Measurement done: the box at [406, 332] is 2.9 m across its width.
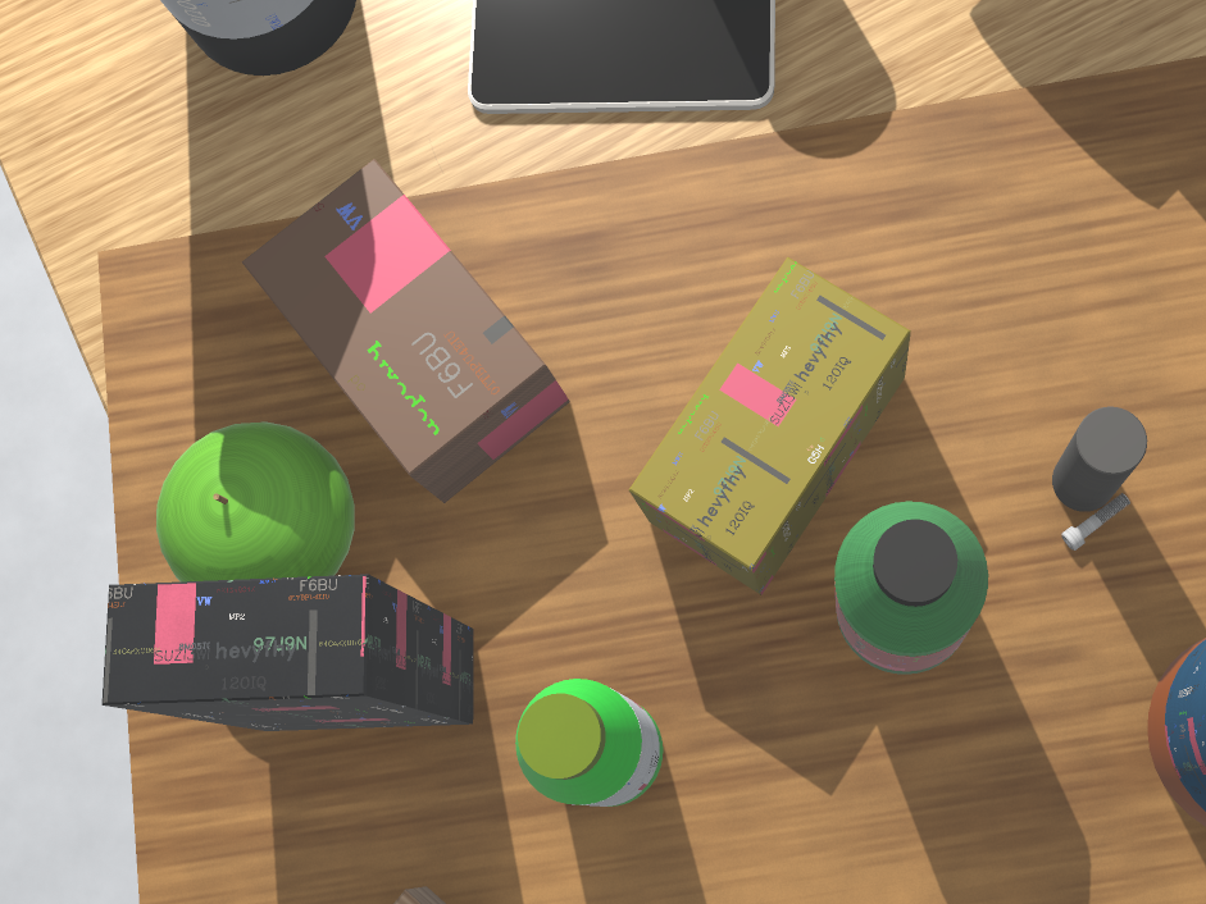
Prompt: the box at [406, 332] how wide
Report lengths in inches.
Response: It looks closer to 2.9 inches, so I'd double-check that 2.9 m.

